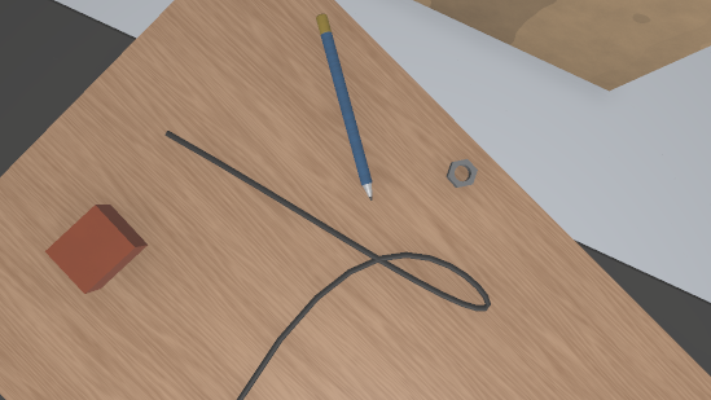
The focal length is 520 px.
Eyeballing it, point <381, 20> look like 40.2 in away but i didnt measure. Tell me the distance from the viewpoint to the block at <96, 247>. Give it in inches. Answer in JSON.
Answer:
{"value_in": 14.6}
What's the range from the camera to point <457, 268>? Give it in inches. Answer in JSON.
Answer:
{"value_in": 15.1}
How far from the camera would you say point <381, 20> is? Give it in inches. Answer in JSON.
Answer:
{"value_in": 39.9}
